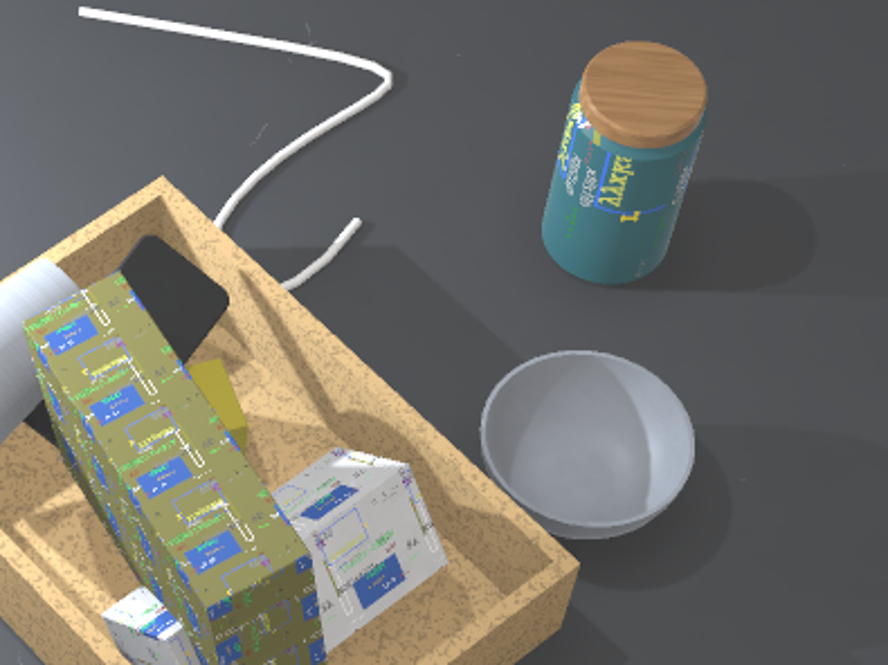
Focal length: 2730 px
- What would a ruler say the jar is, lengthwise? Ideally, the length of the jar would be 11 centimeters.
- 16 centimeters
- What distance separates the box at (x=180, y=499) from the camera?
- 148 centimeters
